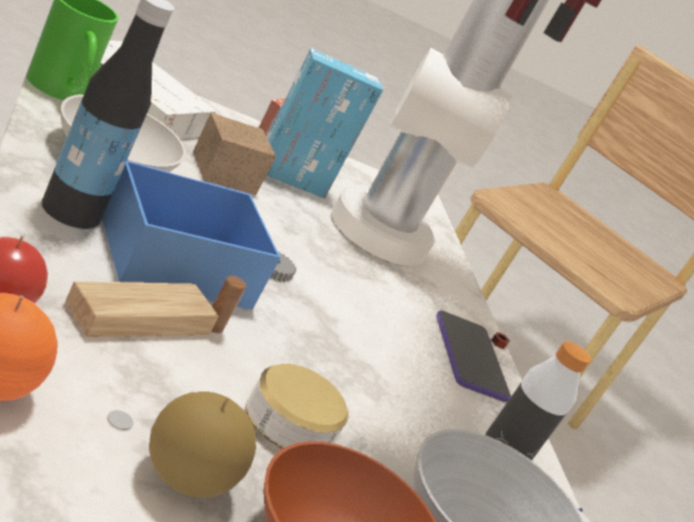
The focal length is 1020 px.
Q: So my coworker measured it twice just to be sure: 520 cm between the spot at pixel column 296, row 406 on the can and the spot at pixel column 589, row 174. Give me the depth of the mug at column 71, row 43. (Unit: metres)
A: 1.498 meters
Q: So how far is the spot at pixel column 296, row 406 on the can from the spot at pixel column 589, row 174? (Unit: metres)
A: 5.2 meters
